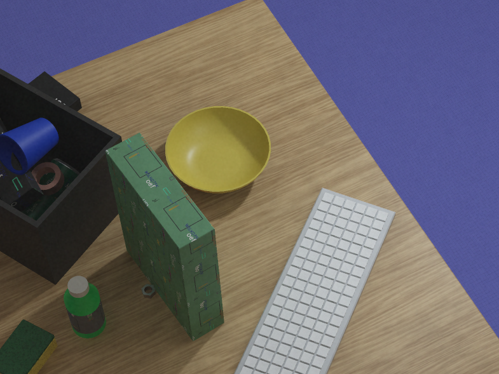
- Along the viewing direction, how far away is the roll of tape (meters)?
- The roll of tape sits about 2.02 m away.
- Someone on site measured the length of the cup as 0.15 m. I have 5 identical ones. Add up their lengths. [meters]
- It works out to 0.75 m.
